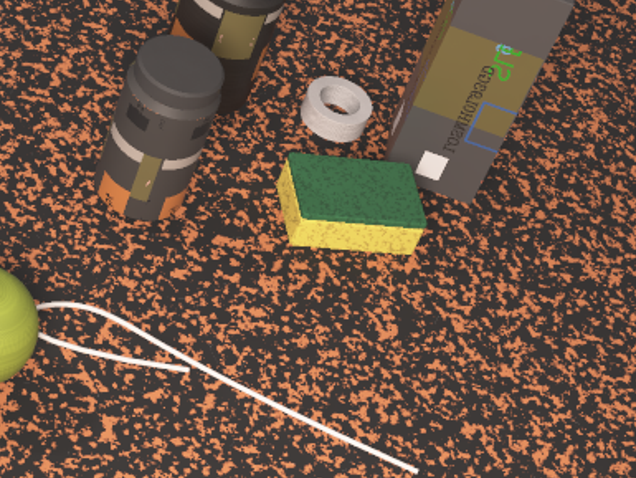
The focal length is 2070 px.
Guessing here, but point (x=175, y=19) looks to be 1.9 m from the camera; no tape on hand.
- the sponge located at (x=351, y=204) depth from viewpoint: 1.46 m.
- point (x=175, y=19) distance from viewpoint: 1.5 m.
